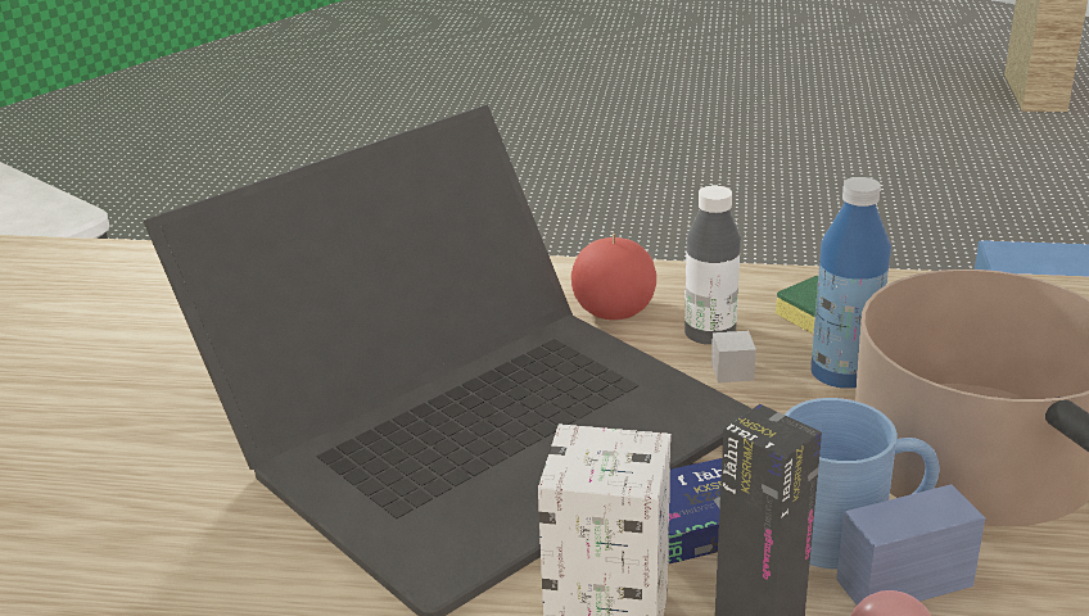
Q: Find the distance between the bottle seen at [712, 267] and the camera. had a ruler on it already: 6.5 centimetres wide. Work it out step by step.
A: Actual size ≈ 6.5 cm (given)
Opposite edges: (685, 264), (738, 266)
Apparent size = √((738 − 685)² + (266 − 264)²) = 53 px
Focal length ≈ 1280 px
Depth = focal length × actual size / apparent size = 1280 × 6.5 / 53 = 157.0 cm
